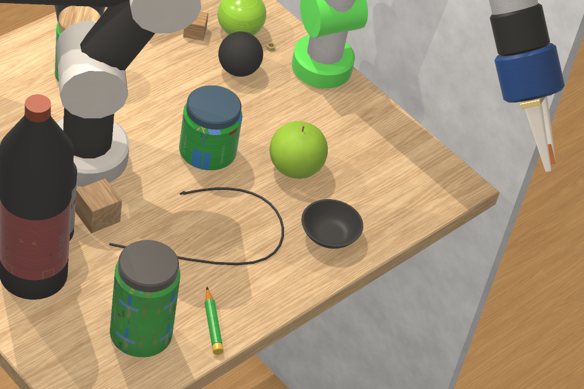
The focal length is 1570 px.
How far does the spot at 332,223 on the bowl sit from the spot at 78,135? 0.37 m.
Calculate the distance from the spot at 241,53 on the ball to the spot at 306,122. 0.17 m.
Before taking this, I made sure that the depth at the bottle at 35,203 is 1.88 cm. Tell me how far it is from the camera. I think there's been a mix-up: it looks like 1.88 m, not 1.88 cm.
